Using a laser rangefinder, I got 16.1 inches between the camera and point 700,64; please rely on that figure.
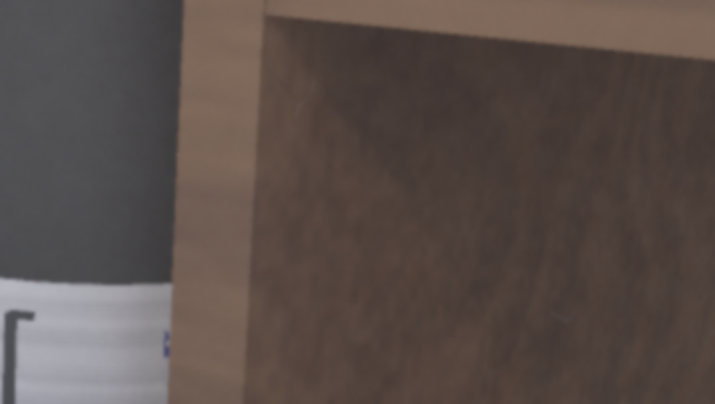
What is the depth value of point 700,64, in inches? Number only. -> 16.1
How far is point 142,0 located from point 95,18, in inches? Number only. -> 0.4
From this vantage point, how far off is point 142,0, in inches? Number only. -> 10.9
